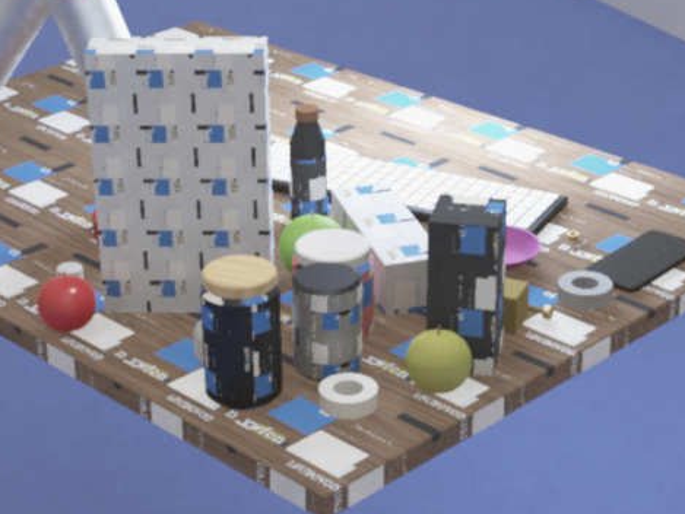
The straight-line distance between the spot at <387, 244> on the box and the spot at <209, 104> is 27 centimetres.
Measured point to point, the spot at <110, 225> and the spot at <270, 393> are 30 centimetres apart.
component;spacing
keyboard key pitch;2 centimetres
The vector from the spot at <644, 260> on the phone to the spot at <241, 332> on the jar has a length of 57 centimetres.
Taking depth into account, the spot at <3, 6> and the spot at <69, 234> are 32 centimetres apart.
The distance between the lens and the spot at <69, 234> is 217 centimetres.
